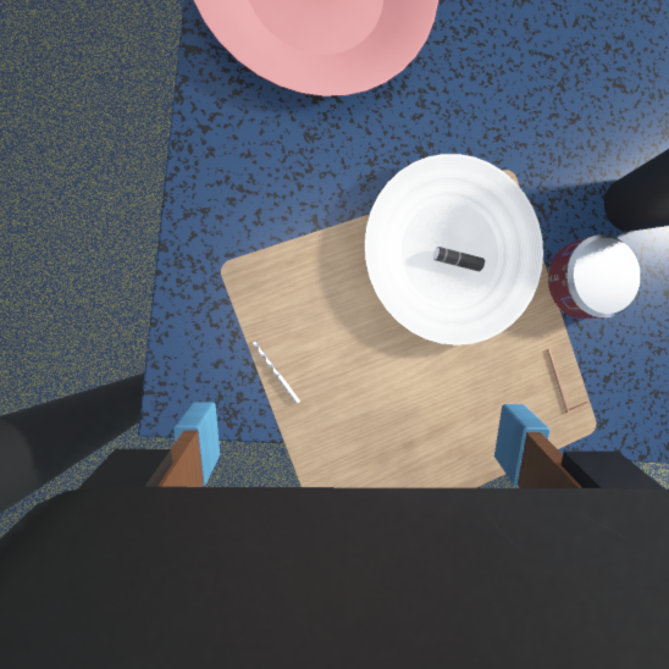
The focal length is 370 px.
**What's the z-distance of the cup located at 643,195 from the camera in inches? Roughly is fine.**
14

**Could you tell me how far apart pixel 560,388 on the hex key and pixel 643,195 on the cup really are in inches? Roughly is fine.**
8

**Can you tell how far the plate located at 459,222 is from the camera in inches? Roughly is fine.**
15

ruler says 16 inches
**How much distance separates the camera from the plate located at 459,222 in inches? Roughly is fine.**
16

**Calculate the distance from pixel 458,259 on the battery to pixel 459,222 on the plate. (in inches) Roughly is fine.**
2

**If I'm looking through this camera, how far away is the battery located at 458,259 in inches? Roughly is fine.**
15

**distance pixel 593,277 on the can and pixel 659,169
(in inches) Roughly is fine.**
5

